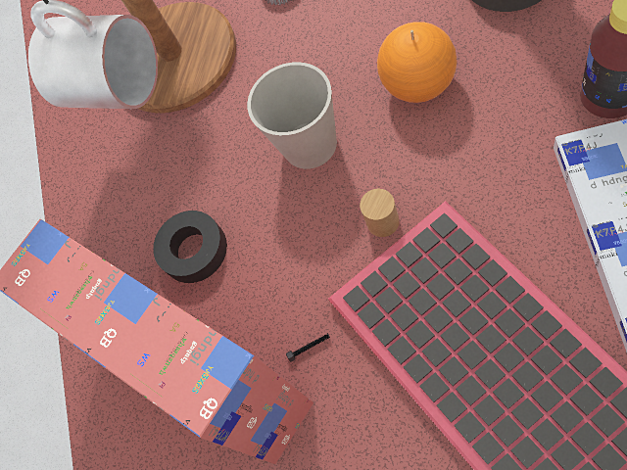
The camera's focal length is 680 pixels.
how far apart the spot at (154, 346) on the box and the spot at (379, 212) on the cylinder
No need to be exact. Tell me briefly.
I get 22 cm.

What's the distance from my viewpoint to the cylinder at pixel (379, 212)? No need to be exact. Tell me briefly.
The camera is 56 cm from the cylinder at pixel (379, 212).

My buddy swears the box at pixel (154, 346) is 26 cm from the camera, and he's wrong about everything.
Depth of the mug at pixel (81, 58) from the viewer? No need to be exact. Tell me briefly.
Looks like 56 cm.

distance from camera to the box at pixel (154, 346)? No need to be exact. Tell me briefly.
Roughly 42 cm.

